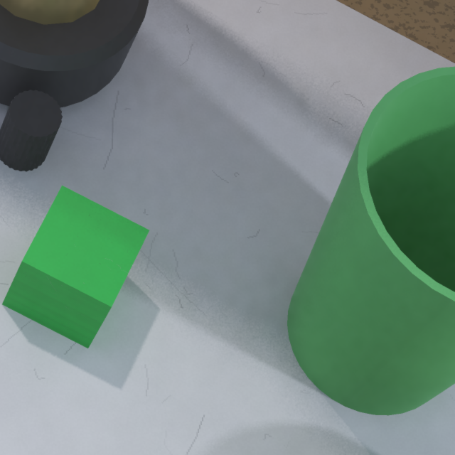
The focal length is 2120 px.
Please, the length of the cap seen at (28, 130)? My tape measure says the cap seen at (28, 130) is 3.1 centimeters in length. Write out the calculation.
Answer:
True size ≈ 3.1 cm (as stated)
Answer: 3.1 cm
